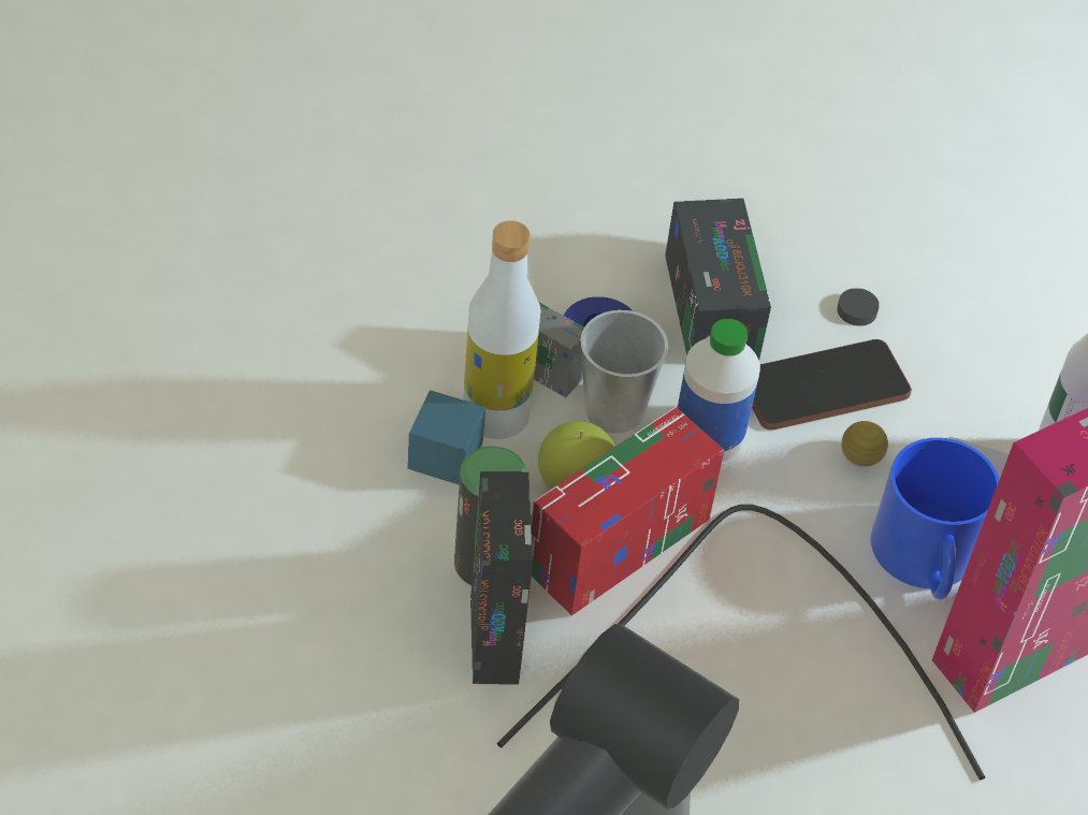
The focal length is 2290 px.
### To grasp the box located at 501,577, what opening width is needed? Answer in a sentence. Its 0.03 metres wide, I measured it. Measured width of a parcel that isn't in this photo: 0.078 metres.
It's 0.03 metres.

